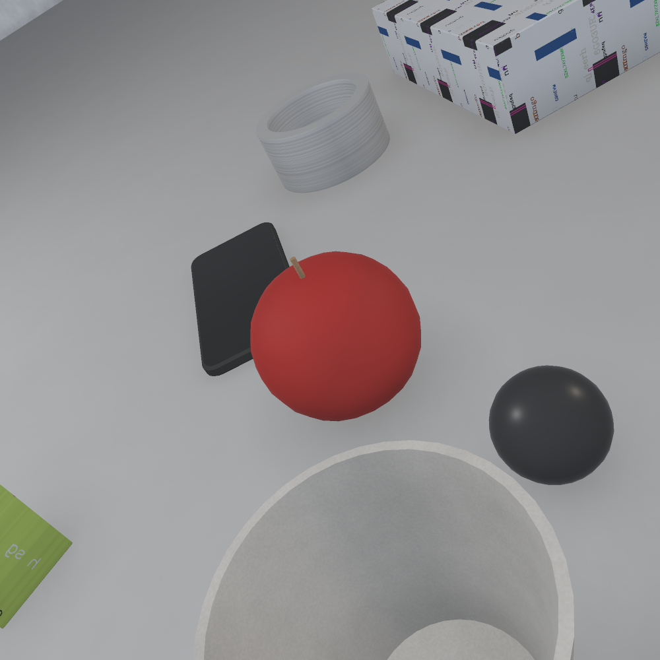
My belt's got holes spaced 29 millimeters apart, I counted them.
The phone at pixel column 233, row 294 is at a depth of 419 millimeters.
